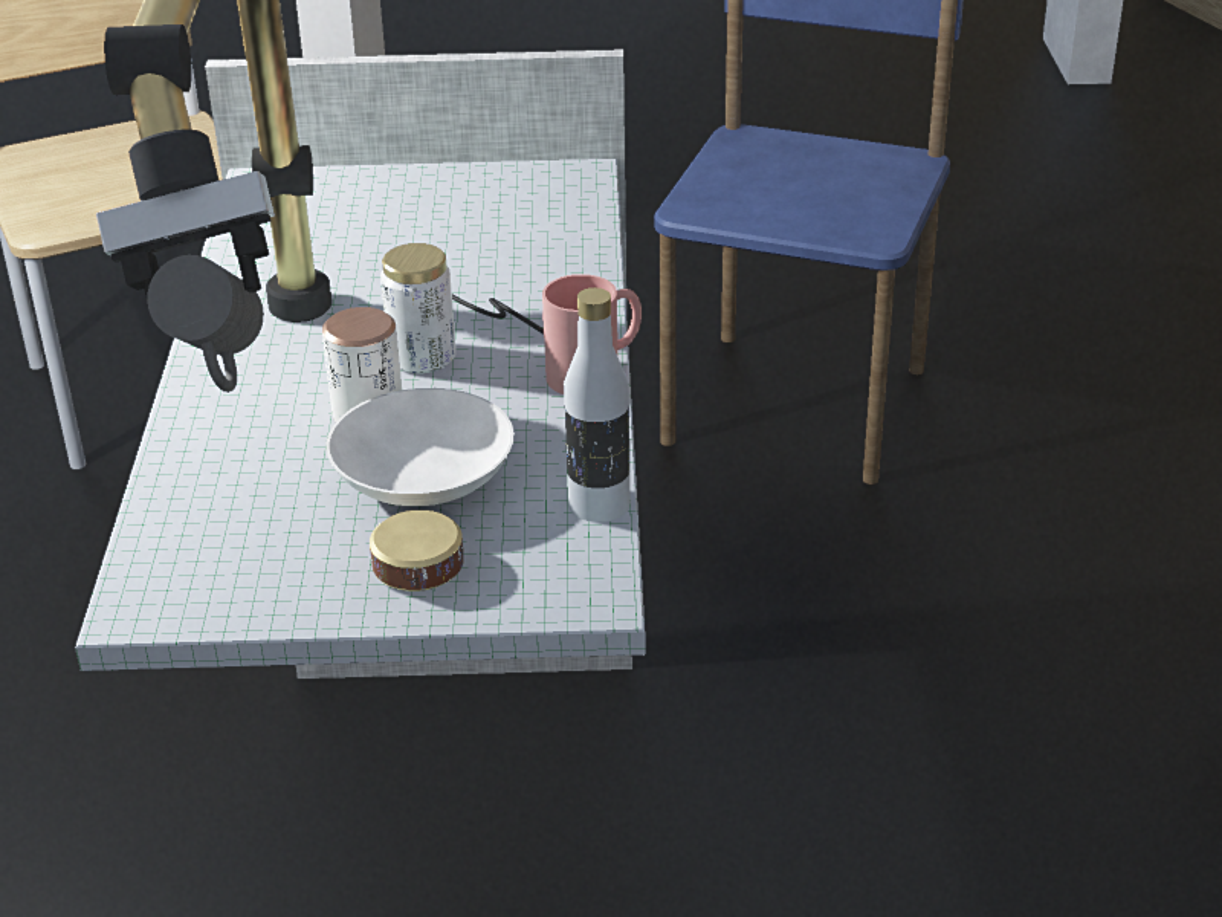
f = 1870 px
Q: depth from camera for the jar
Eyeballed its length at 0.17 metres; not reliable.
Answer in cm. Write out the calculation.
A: Physical size ≈ 13.8 cm
Edge pixels: (412, 243), (424, 372)
Size in pixels = √((424 − 412)² + (372 − 243)²) = 130 px
Depth = focal length × physical size ÷ size in pixels = 1870 × 13.8 ÷ 130 = 198.5 cm
